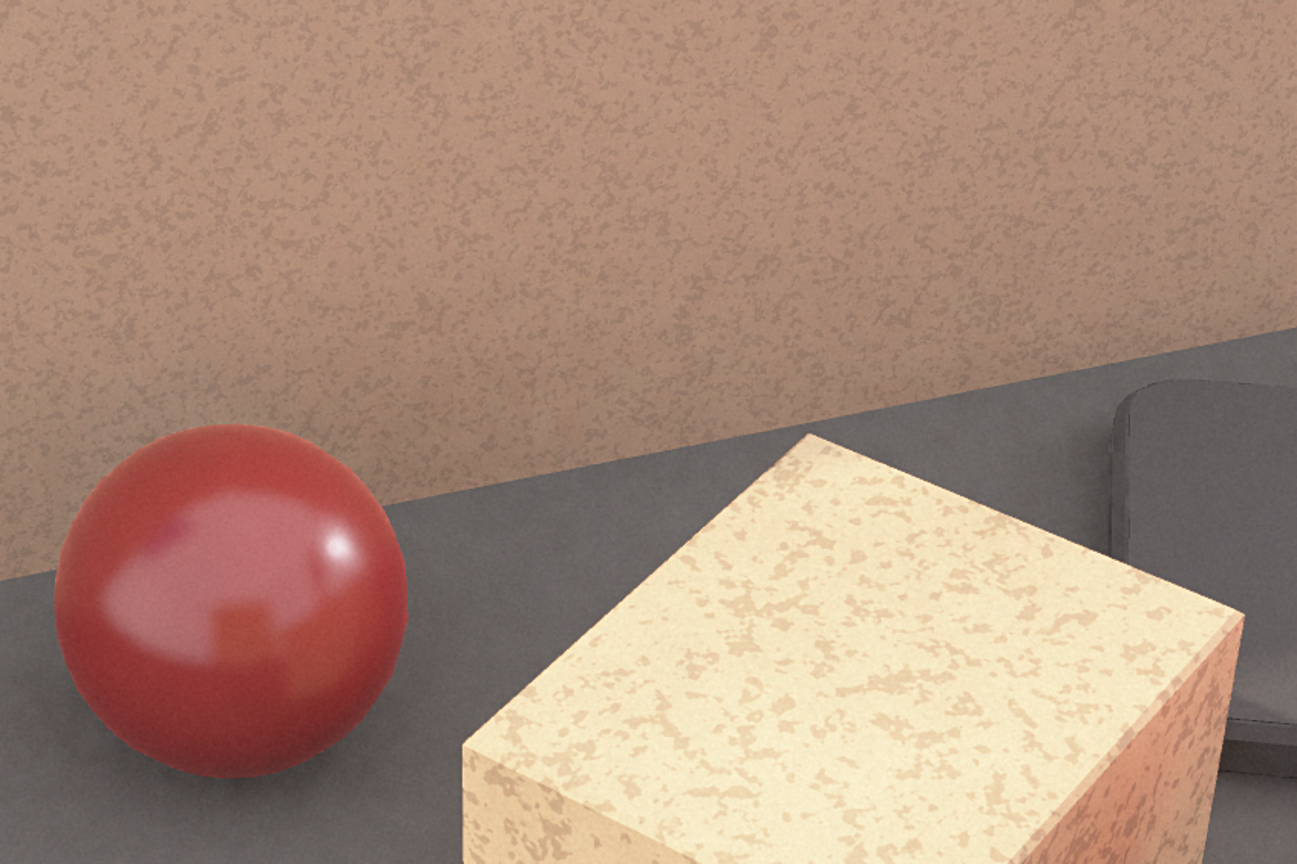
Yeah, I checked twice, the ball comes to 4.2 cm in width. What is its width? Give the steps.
Real size ~ 4.2 cm, as given
So the width is 4.2 cm.
